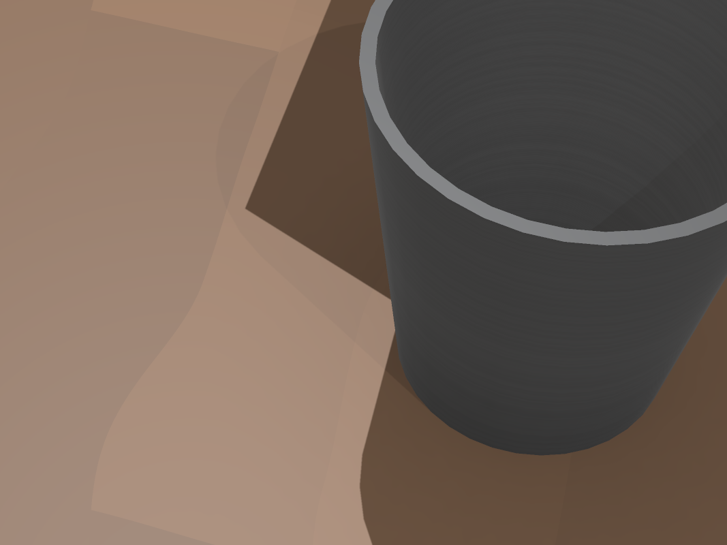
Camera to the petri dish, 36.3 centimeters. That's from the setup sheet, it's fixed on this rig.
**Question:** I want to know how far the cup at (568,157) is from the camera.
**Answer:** 44.4 centimeters

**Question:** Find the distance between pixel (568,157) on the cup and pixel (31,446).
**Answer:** 12.9 centimeters

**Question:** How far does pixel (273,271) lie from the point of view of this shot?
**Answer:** 45.6 centimeters

